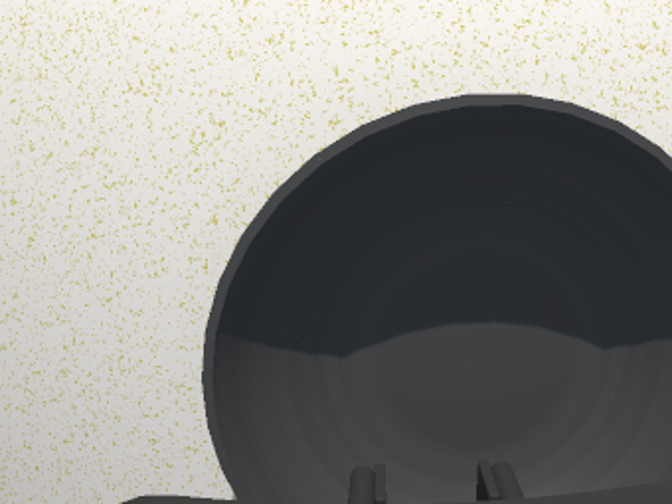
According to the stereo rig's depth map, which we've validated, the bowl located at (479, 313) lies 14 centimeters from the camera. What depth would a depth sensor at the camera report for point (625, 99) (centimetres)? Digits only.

13.3

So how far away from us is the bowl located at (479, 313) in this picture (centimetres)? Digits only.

14

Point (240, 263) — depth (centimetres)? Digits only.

11.5

